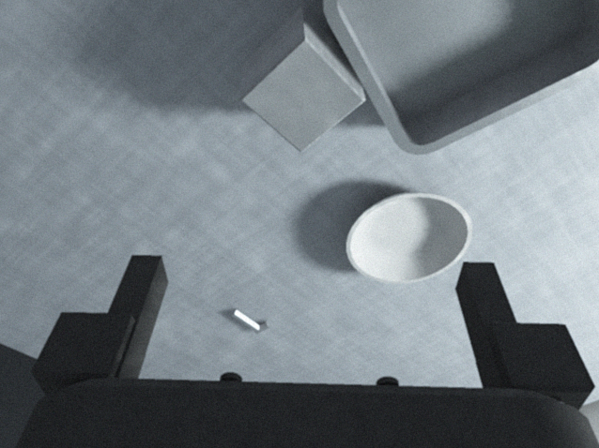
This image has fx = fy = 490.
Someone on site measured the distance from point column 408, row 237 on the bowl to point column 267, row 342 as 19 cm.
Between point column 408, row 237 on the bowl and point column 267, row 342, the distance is 19 cm.
